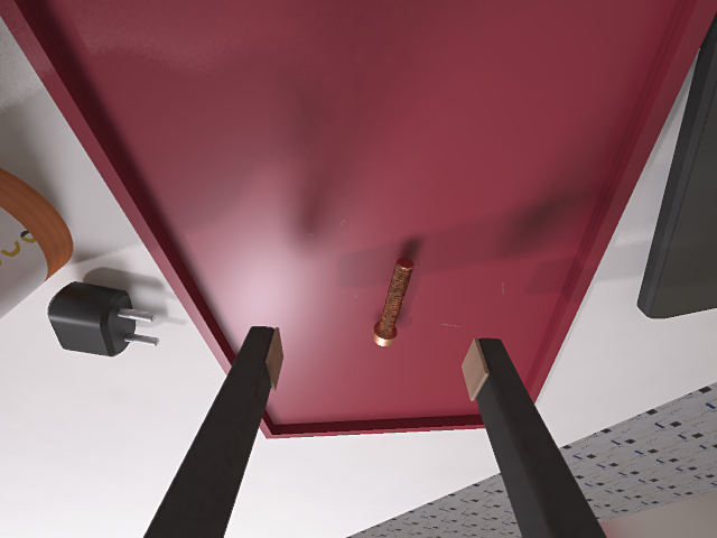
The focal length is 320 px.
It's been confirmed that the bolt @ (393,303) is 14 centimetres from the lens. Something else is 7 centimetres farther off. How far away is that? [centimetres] 21 centimetres
